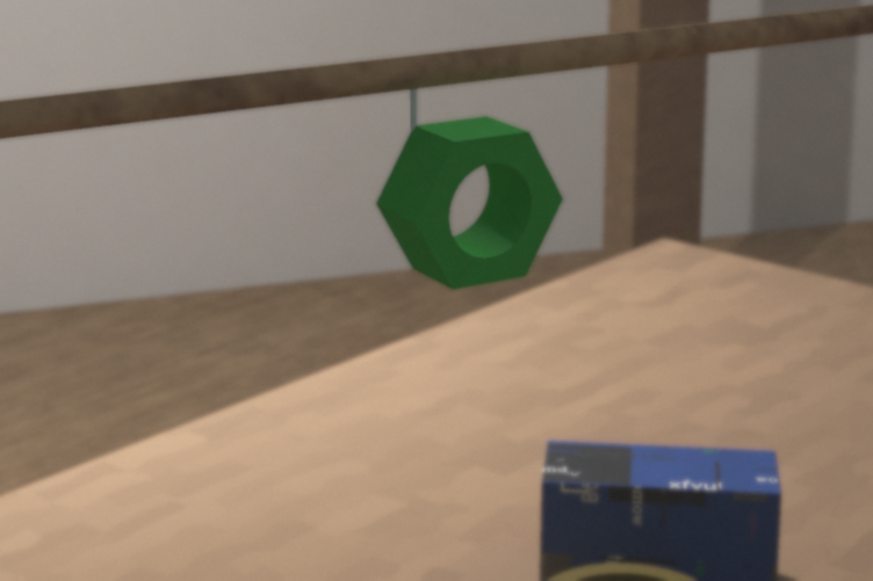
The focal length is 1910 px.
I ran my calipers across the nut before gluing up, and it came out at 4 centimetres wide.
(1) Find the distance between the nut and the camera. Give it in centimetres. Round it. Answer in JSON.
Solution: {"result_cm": 46}
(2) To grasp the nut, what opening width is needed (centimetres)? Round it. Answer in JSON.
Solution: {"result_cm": 4}
